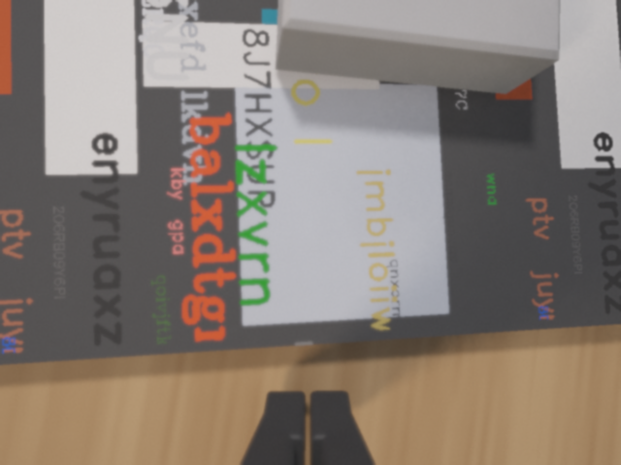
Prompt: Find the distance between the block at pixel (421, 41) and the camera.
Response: It's 9.5 cm away.

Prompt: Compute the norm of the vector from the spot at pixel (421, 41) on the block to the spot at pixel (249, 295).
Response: 6.5 cm

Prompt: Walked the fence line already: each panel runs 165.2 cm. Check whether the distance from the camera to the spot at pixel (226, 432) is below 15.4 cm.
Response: Yes

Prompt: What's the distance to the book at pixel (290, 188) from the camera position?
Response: Looks like 11.2 cm.

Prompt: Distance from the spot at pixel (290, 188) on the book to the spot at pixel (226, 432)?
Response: Looks like 6.1 cm.

